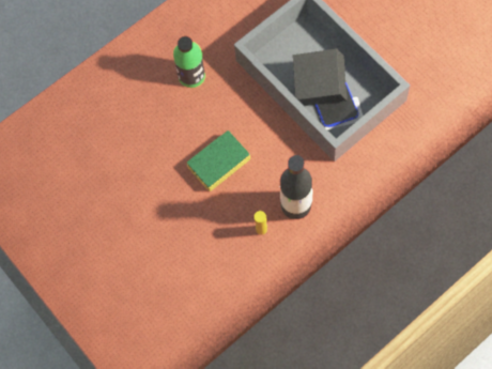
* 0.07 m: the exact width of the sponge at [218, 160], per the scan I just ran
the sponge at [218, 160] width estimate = 0.07 m
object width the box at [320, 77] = 0.09 m
